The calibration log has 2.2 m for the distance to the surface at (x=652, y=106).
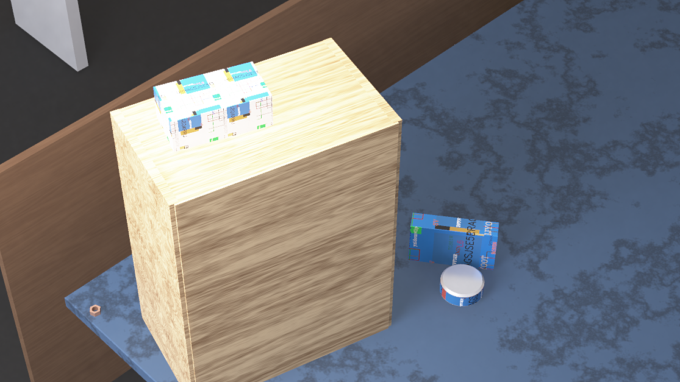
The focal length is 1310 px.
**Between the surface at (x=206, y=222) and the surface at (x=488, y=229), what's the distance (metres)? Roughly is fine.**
0.5 m.

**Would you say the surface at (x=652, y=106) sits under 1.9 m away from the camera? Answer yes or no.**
No.

